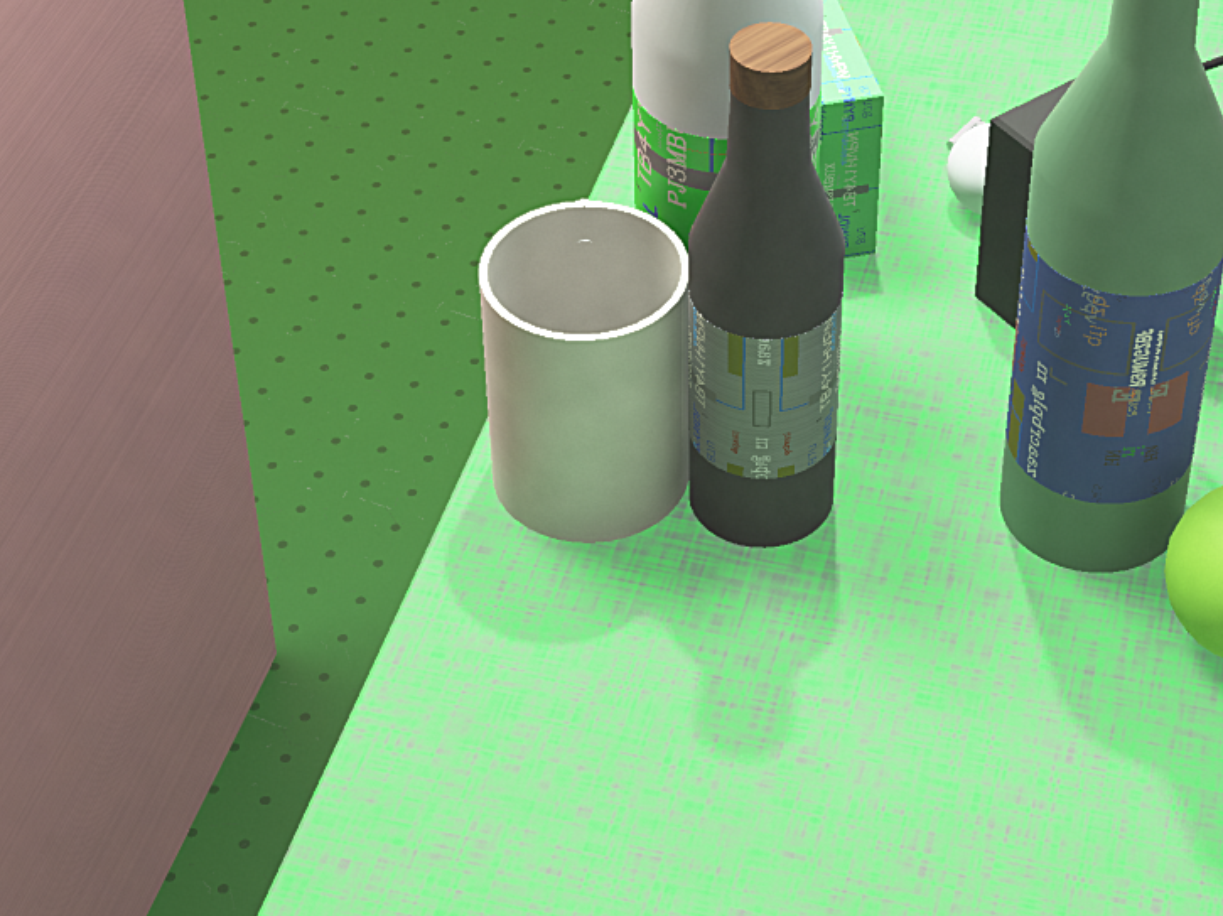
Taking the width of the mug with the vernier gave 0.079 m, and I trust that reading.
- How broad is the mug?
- 0.079 m
